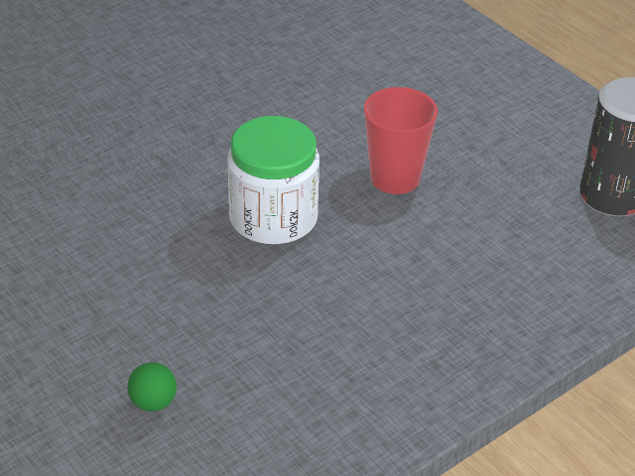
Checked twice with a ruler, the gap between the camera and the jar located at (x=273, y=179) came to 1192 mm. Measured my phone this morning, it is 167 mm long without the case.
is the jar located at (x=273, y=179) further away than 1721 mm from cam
no
